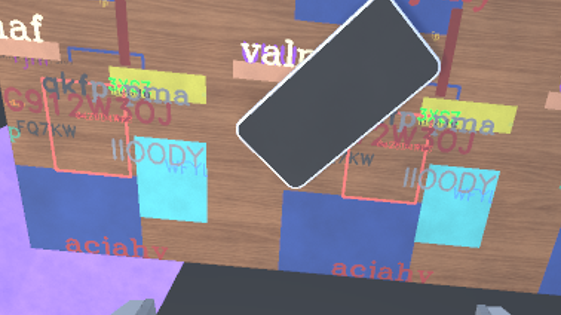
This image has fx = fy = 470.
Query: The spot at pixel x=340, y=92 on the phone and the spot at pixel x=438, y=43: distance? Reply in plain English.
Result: About 8.2 centimetres apart.
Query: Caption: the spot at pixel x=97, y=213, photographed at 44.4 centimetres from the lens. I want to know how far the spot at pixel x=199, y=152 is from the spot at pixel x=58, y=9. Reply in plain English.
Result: I get 15 centimetres.
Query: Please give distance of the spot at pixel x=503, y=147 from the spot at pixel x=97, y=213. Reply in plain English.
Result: 36.8 centimetres
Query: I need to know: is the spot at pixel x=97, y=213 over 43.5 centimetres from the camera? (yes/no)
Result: yes
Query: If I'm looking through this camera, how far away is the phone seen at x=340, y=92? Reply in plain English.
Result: The camera is 37.1 centimetres from the phone seen at x=340, y=92.
